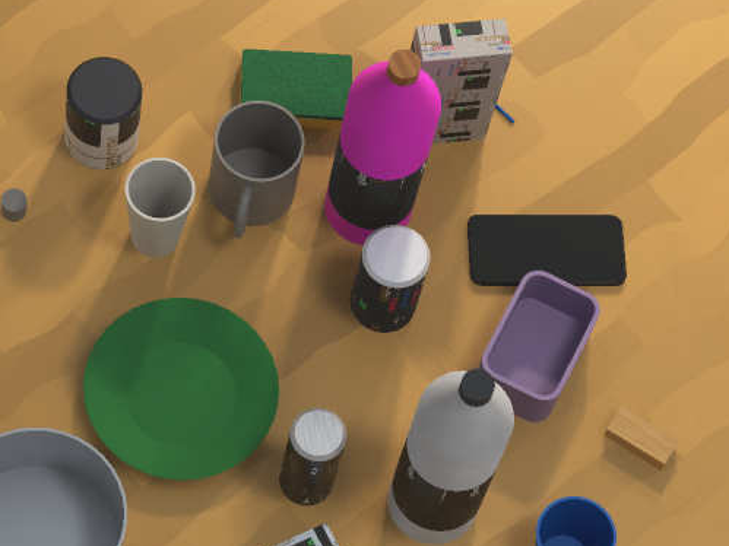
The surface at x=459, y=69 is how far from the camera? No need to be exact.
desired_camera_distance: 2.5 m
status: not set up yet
3 m

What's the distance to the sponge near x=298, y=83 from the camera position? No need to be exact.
3.1 m

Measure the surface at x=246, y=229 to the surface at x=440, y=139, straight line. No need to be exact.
0.2 m

